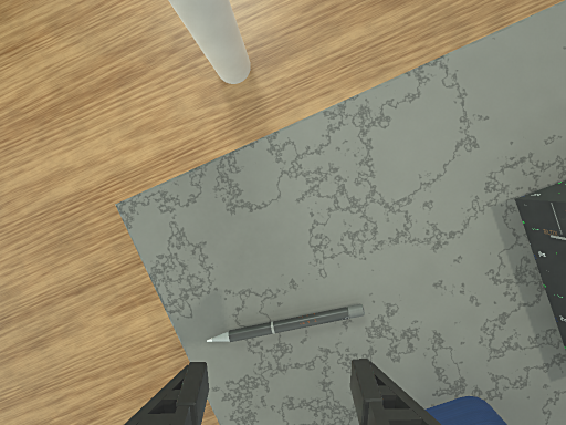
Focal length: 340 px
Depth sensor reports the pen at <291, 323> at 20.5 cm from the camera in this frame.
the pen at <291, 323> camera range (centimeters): 20.5
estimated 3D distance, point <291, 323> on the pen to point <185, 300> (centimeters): 6.7
